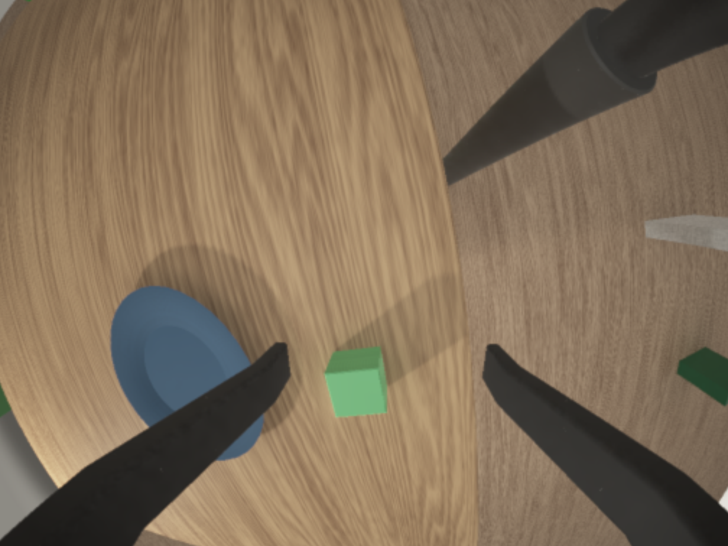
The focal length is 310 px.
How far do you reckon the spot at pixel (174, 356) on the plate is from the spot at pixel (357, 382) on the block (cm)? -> approx. 18 cm
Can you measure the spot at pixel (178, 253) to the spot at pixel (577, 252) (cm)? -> approx. 131 cm
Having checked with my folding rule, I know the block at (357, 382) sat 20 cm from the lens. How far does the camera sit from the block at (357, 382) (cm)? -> 20 cm
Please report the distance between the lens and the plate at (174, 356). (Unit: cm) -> approx. 25 cm
